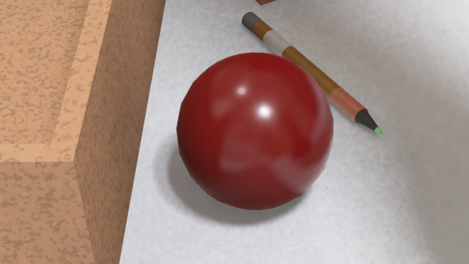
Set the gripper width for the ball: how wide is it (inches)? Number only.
2.2
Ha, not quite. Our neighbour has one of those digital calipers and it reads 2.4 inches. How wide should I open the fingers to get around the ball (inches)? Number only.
2.4
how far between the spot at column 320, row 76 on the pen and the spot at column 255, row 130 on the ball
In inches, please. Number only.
3.9
